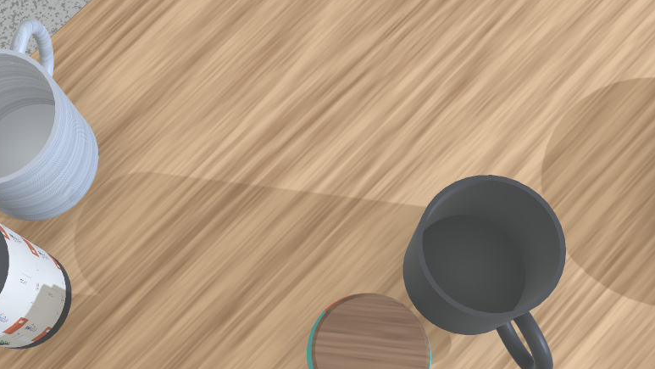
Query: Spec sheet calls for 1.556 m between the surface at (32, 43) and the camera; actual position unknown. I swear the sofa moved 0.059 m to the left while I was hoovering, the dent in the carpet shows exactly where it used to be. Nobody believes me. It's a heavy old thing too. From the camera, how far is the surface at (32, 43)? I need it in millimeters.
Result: approximately 1389 mm
